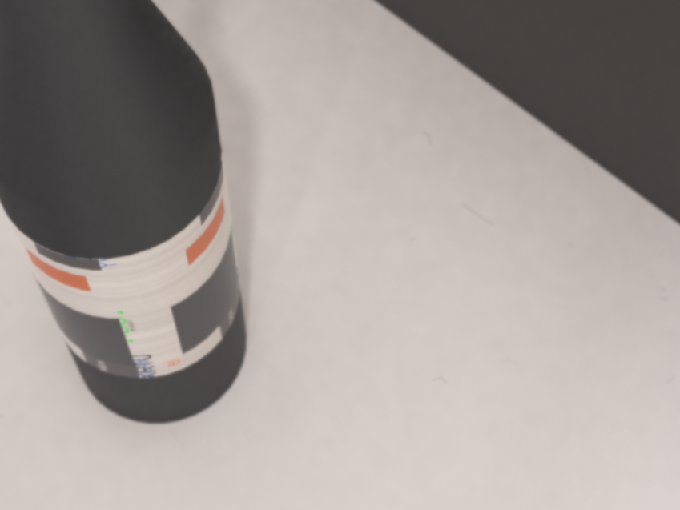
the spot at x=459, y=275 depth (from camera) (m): 0.413
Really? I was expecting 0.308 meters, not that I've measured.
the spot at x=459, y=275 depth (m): 0.413
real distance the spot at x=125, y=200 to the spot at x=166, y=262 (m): 0.034
